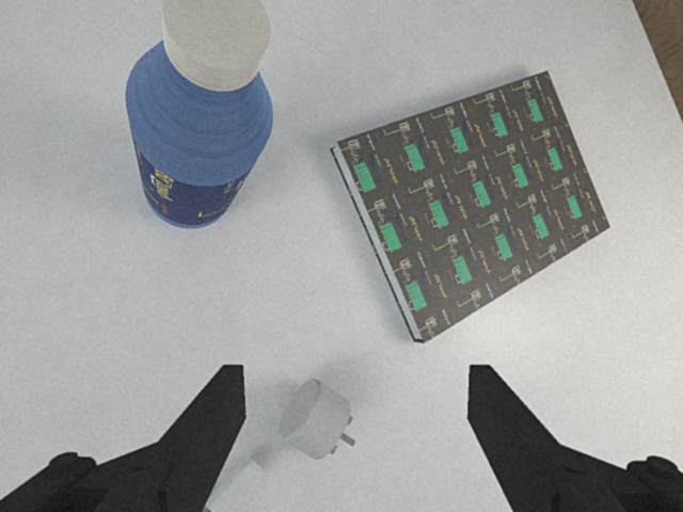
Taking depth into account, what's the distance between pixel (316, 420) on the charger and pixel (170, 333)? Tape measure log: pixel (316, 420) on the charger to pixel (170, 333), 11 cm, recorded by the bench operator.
11 cm.
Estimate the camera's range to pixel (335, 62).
34.3 cm.
